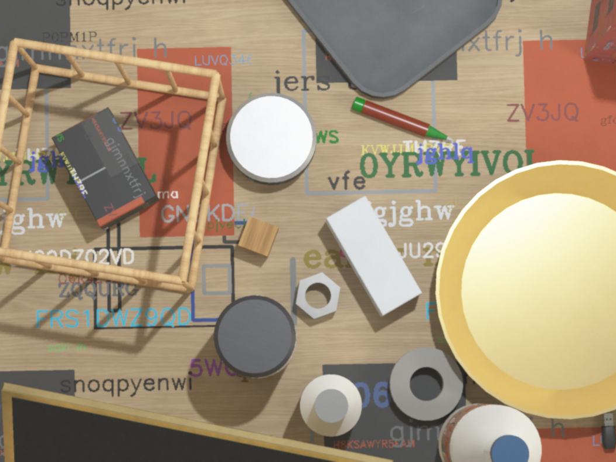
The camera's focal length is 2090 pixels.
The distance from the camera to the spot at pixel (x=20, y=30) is 2 meters.
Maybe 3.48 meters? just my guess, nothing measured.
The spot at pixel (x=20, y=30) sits 2 meters from the camera.
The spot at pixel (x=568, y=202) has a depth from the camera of 1.99 meters.
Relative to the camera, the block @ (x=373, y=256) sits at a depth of 1.94 meters.
